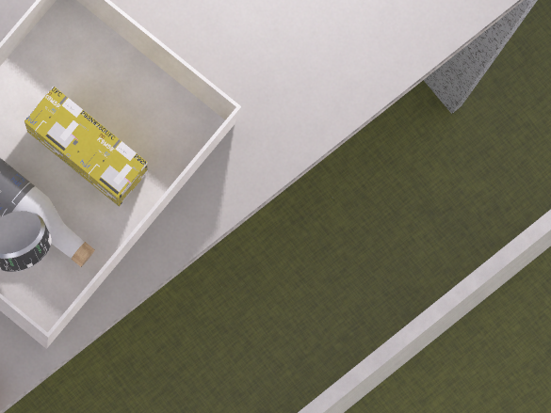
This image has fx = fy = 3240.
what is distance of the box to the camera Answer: 4.27 m
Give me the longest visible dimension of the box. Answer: 0.17 m
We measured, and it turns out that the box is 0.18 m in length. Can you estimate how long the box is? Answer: 0.18 m
